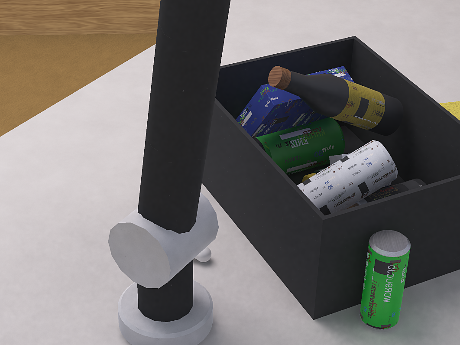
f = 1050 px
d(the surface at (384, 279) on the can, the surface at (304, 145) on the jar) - 0.36 m
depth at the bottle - 1.52 m
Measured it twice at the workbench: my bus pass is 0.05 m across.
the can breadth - 0.05 m
